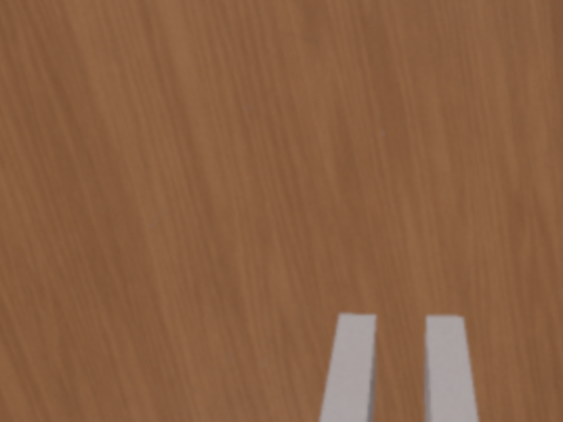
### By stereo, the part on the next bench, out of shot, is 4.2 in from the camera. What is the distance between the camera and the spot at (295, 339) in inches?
Close to 10.6 in.

